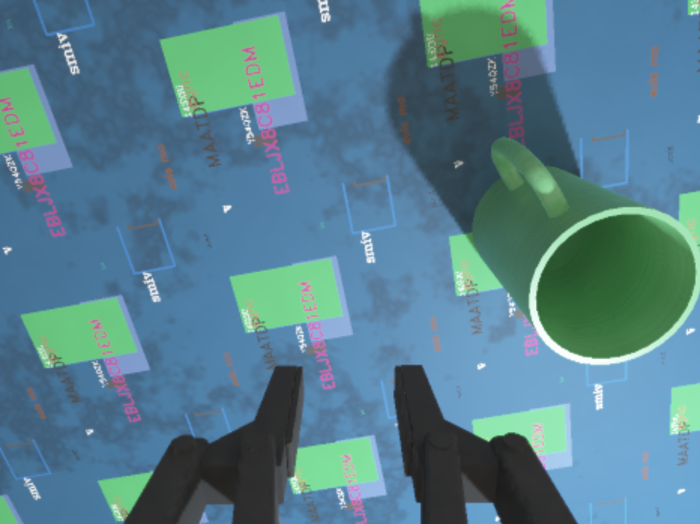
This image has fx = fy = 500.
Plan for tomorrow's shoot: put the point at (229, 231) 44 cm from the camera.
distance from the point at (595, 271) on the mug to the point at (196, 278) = 26 cm
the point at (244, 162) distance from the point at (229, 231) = 5 cm
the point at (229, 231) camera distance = 33 cm
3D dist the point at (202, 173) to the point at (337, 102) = 10 cm
